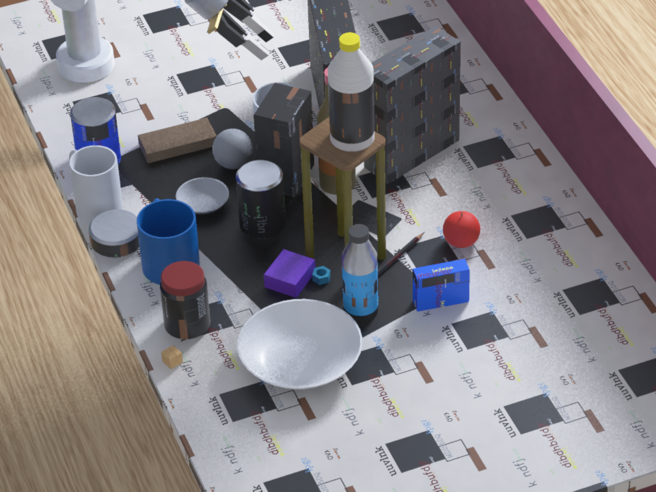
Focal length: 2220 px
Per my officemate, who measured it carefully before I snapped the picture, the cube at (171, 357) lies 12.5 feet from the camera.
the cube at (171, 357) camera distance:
12.5 feet
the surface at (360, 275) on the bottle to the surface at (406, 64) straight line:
1.5 feet
